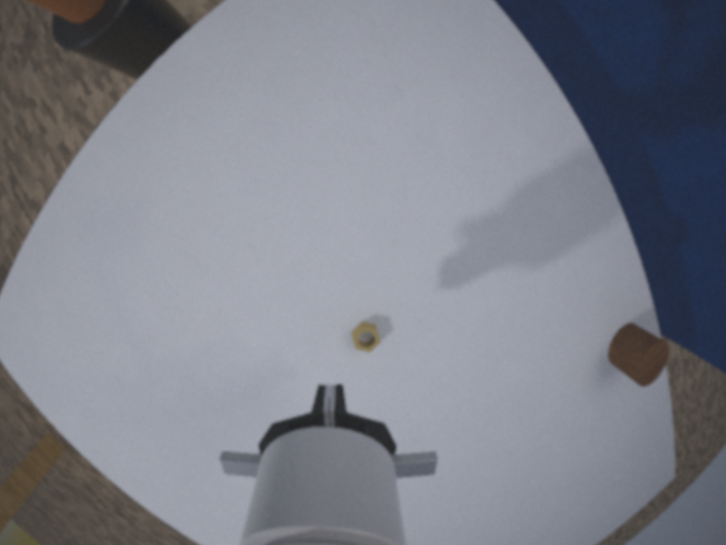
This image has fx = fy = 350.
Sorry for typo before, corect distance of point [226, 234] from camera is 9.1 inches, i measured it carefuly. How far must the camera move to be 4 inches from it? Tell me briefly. Going by the figure you gave, it's 5.1 inches.
